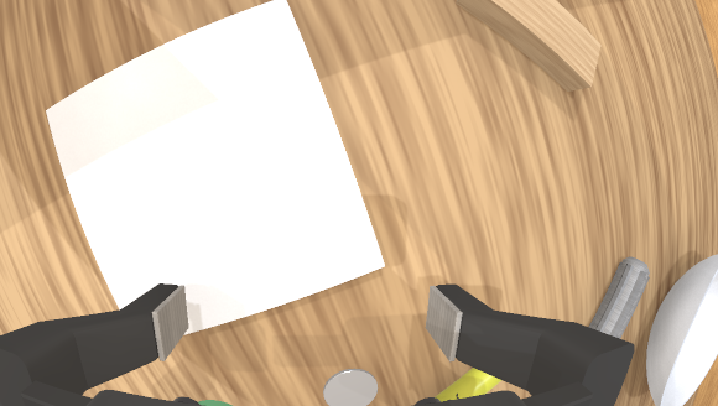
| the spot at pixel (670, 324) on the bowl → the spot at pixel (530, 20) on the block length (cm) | 19.9 |
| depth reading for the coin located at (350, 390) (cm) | 13.5 |
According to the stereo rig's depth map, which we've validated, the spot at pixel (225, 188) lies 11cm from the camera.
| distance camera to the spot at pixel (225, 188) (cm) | 11 |
